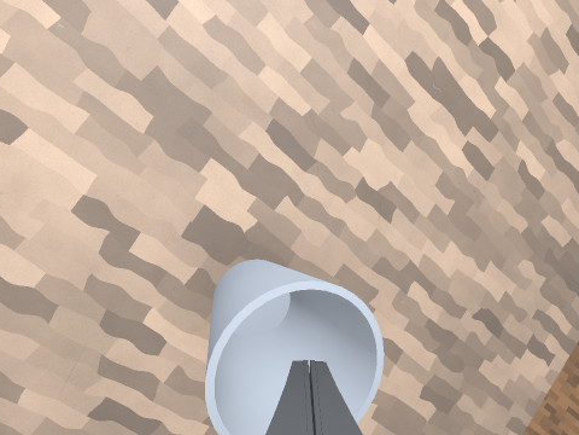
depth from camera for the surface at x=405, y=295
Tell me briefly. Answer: Estimated at 22.3 cm.
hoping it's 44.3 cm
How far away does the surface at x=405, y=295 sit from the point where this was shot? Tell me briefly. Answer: Roughly 22.3 cm from the viewpoint.
